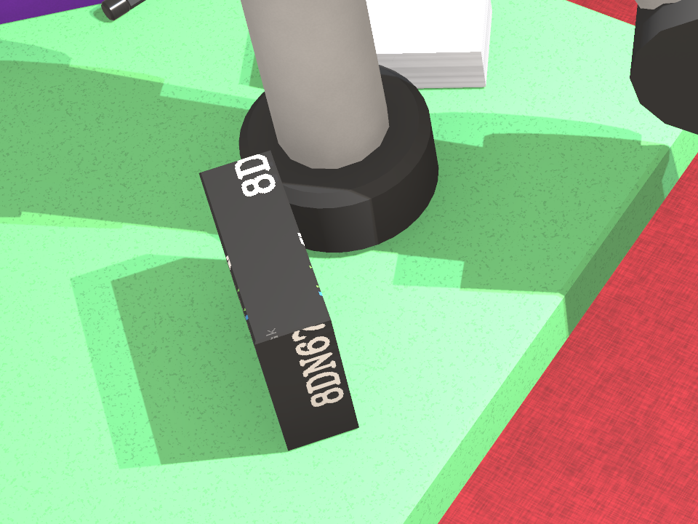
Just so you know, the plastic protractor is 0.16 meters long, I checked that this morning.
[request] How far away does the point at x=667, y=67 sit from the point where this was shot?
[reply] 0.644 meters
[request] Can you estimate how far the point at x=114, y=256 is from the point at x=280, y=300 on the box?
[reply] 0.13 meters
